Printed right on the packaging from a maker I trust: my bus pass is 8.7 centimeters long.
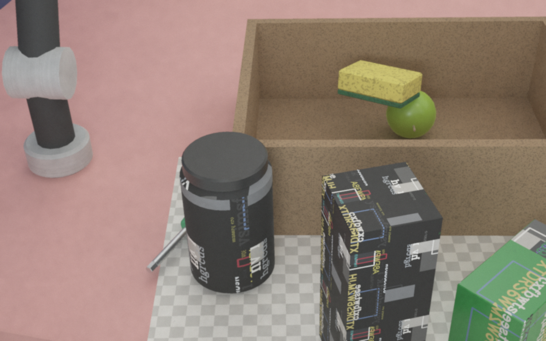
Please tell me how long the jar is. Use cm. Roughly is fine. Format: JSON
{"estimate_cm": 16}
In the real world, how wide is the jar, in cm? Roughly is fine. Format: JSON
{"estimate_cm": 9}
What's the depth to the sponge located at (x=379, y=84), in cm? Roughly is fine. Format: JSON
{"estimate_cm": 92}
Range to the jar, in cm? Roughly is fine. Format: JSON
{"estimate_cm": 71}
